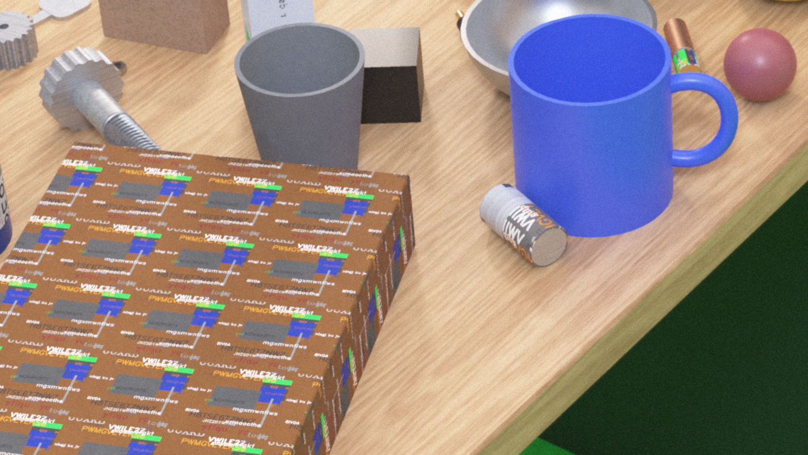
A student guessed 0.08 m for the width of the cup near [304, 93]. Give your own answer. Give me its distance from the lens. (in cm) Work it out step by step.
Real span ~ 6.8 cm
Endpoints: (241, 90), (361, 97)
Span in pixels = sqrt((361 - 241)**2 + (97 - 90)**2) = 120 px
Focal length ~ 2970 px
Distance = focal length * real span / span in pixels = 2970 * 6.8 / 120 = 168.3 cm
